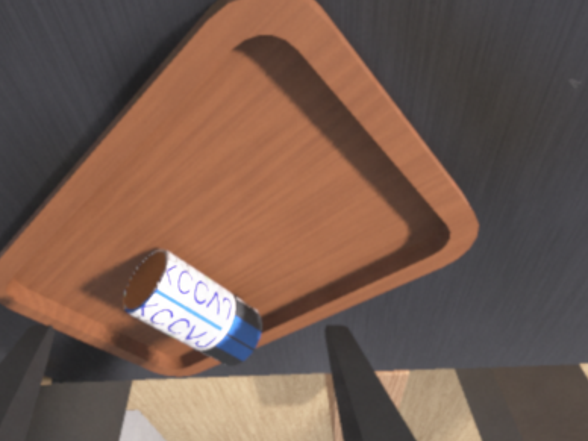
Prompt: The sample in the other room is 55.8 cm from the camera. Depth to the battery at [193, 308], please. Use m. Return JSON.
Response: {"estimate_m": 0.131}

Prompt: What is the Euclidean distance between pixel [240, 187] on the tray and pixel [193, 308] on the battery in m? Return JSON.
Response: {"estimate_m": 0.046}

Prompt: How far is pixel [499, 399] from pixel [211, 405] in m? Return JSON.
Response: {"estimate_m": 1.436}

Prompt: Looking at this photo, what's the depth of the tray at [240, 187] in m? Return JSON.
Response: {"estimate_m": 0.124}

